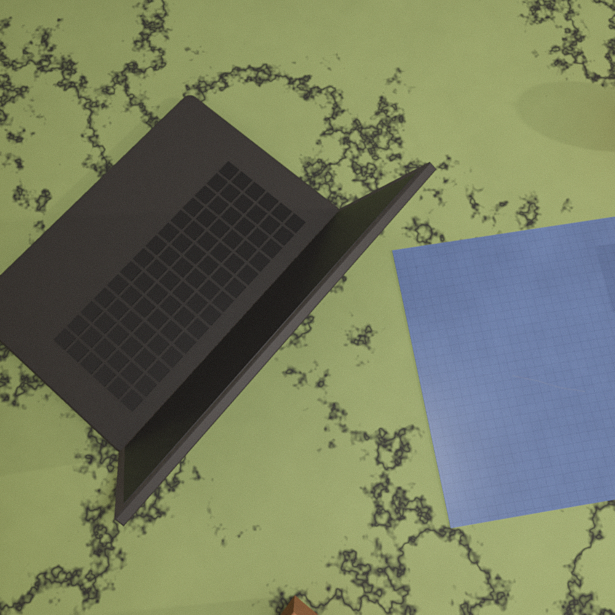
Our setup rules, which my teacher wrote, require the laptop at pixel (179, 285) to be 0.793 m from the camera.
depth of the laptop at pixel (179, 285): 0.637 m.
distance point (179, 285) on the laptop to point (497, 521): 0.391 m.
